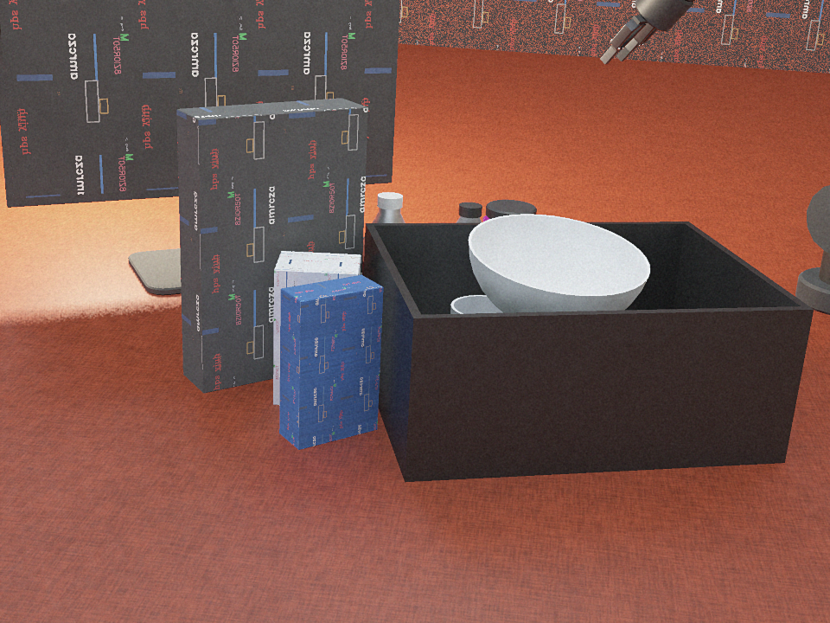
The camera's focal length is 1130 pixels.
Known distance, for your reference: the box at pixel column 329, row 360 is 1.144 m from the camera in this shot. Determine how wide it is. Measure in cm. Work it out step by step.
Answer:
Distance = 114.4 cm (your figure)
Edges: (280, 362), (380, 362)
Apparent size = 380 - 280 = 100 px
Real size = distance * apparent size / focal length = 114.4 * 100 / 1130 = 10.1 cm
